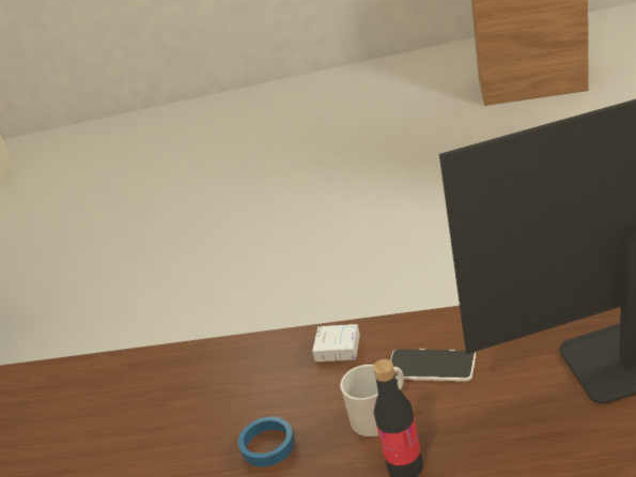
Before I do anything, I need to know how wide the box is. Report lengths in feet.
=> It's about 0.3 feet across.
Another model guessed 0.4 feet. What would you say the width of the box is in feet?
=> Around 0.3 feet across.
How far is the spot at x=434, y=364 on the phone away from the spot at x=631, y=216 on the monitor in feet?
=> That's roughly 1.5 feet.
